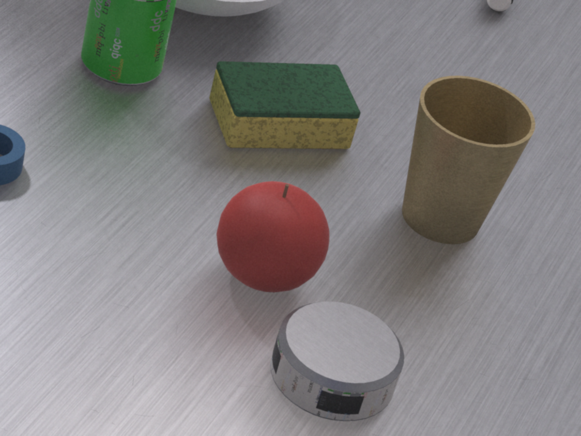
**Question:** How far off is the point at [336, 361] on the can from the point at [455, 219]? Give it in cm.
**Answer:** 20.7

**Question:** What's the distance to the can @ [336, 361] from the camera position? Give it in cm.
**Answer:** 111.3

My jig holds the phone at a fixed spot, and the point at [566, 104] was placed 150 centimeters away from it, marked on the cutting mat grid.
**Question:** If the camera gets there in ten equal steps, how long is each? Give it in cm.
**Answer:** 15

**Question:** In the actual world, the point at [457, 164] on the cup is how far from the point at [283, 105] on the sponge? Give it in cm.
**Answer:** 16.2

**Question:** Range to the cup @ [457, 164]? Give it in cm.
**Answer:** 125.1

